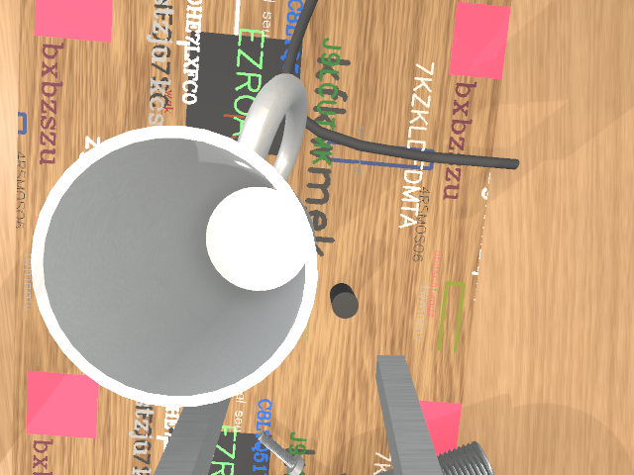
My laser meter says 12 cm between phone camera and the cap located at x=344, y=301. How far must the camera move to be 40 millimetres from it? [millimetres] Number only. 80
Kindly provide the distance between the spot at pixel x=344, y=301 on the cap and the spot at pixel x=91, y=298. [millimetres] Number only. 84
